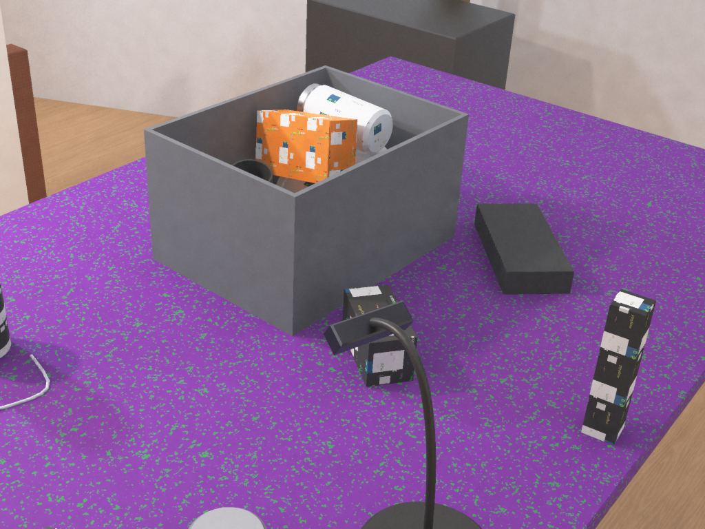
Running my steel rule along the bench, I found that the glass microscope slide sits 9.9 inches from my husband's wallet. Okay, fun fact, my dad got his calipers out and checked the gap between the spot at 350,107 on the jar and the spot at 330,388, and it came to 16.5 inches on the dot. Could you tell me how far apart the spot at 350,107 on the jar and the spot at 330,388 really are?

16.5 inches.

